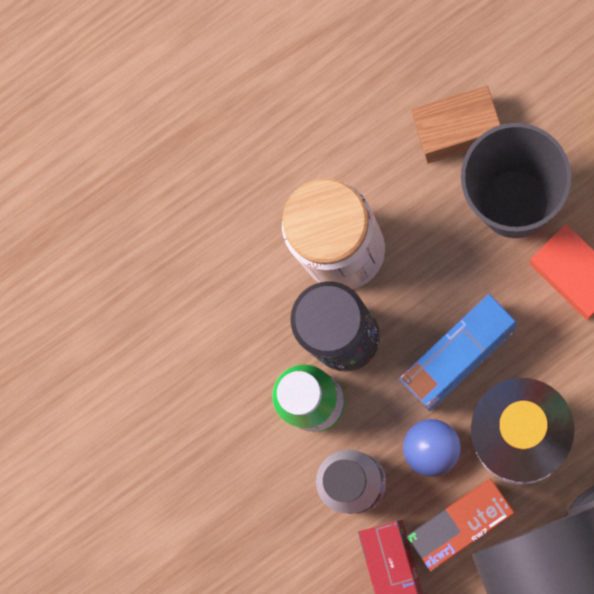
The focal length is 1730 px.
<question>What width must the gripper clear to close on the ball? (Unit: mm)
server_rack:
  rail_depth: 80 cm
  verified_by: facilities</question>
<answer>Probably around 41 mm.</answer>
